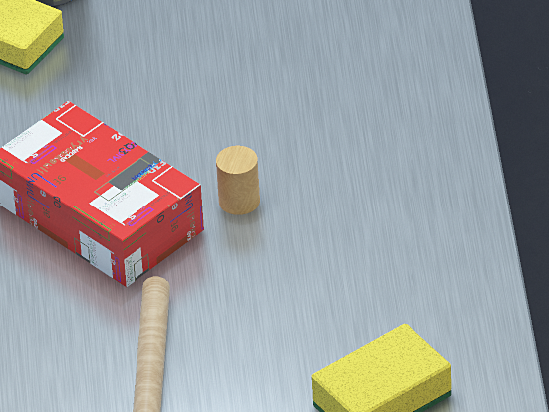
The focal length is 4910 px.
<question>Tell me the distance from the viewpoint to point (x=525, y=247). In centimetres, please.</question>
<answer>About 580 centimetres</answer>
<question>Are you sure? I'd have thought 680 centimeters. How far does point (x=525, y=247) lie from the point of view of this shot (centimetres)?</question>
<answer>About 580 centimetres</answer>
